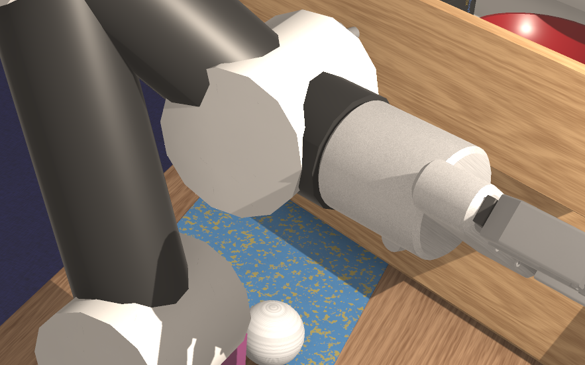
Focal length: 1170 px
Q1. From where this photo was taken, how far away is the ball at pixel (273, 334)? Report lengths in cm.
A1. 97.5 centimetres

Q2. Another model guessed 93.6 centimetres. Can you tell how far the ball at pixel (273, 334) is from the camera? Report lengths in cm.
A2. 97.5 centimetres

